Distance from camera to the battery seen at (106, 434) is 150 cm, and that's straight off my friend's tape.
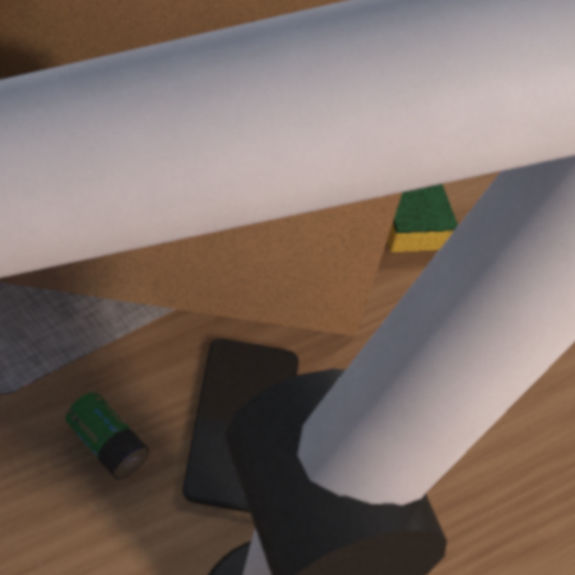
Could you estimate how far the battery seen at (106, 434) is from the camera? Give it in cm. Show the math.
Depth = 150.0 cm (given)
Answer: 150.0 cm
